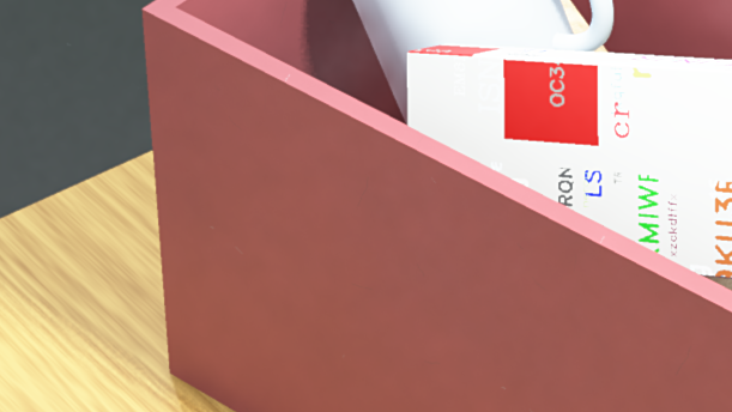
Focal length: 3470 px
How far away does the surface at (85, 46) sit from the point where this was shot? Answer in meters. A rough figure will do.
3.3m
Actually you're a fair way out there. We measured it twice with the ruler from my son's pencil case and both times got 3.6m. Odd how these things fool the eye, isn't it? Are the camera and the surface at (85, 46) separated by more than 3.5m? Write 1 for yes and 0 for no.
1
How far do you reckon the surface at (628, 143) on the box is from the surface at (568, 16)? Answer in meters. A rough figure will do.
0.2m
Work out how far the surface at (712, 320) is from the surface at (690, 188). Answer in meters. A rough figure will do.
0.1m
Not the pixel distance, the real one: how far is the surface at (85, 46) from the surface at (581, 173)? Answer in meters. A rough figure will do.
2m
